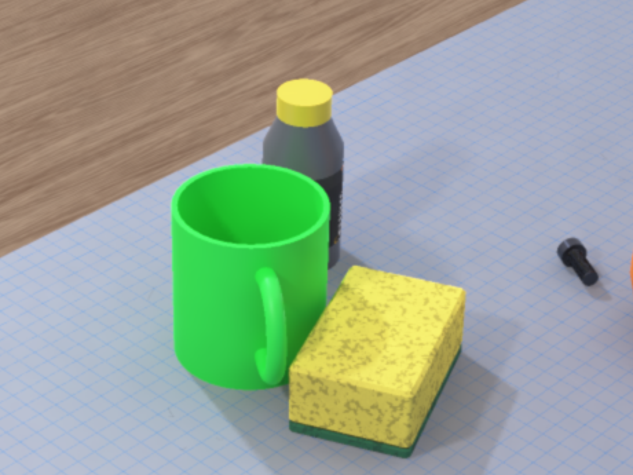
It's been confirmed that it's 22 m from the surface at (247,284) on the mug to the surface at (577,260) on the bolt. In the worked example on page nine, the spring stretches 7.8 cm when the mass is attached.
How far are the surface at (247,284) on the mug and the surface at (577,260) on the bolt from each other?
I think there's been a mix-up: it looks like 22 cm, not 22 m.
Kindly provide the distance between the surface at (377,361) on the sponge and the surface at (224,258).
9.1 cm
